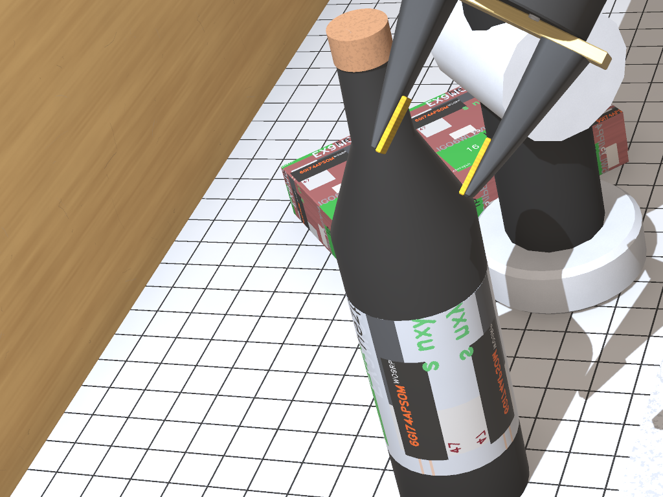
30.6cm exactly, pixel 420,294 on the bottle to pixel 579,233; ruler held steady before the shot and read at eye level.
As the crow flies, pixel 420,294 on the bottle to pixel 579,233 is 30.6cm.
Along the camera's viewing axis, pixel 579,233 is 132cm out.
